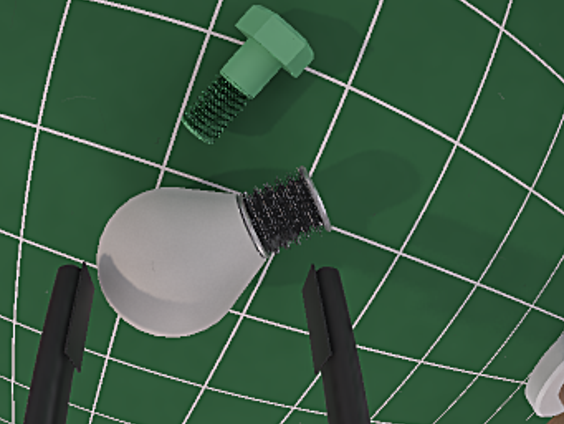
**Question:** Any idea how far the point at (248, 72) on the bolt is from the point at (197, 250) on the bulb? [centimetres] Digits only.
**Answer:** 6.2

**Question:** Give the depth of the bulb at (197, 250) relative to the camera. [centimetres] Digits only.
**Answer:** 12

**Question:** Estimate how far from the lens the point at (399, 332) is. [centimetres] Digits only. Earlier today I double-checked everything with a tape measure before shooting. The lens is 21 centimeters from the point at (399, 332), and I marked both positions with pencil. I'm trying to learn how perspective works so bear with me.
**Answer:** 21

